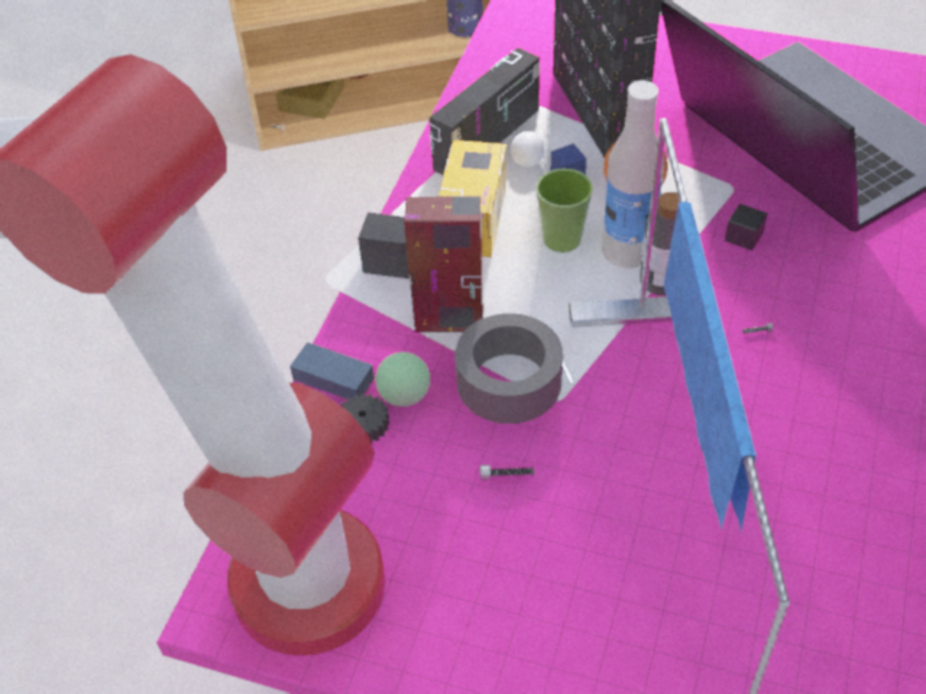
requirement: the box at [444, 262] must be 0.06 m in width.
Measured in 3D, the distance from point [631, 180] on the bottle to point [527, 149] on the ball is 0.22 m.
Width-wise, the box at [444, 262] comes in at 0.08 m.
